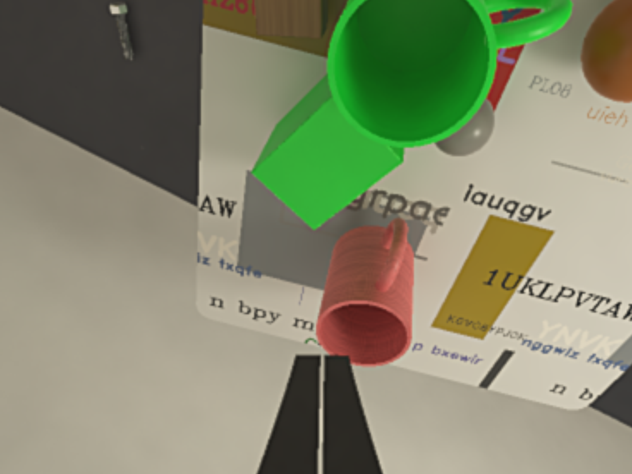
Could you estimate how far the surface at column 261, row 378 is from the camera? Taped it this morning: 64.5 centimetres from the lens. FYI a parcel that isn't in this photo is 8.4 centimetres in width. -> 64.5 centimetres
